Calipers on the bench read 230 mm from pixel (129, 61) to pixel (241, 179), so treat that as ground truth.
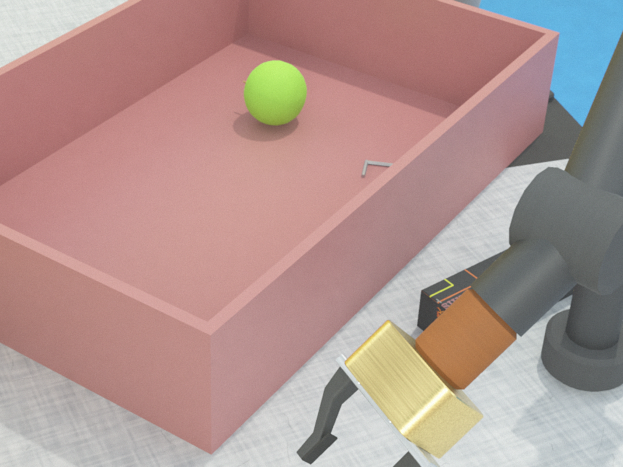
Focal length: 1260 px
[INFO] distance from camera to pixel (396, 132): 1583 mm
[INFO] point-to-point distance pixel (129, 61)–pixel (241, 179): 230 mm
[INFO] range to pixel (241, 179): 1483 mm
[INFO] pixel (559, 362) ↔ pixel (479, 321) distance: 364 mm
